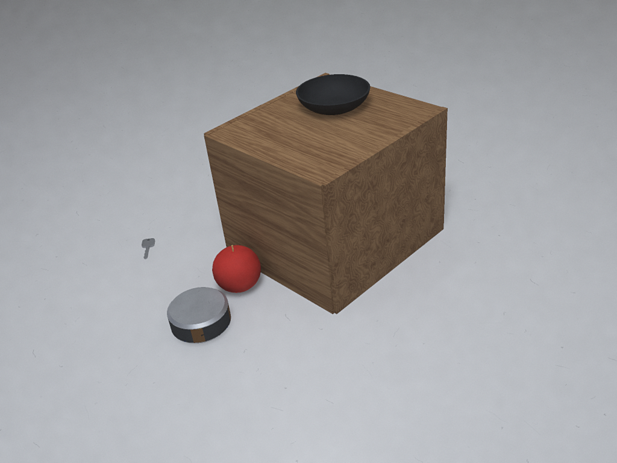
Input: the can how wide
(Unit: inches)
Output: 3.2
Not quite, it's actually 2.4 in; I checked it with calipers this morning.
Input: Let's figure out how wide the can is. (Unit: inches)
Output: 2.4
